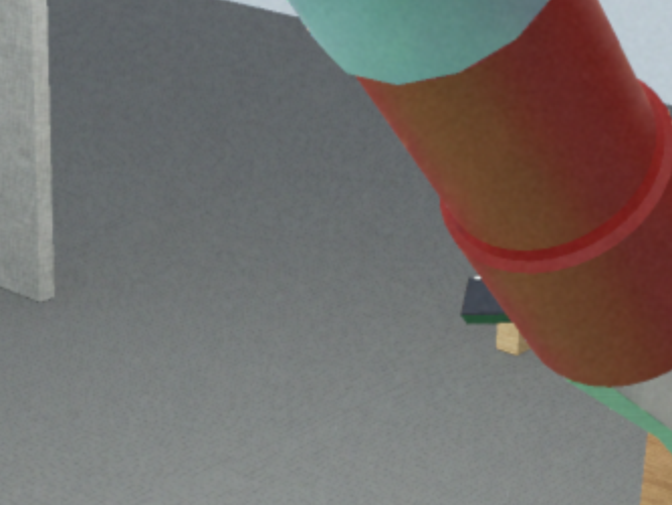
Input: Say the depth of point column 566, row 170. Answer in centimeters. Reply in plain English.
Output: Close to 38.8 cm.
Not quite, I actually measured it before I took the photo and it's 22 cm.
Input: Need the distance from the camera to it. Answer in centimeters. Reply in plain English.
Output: 22 cm from the camera.
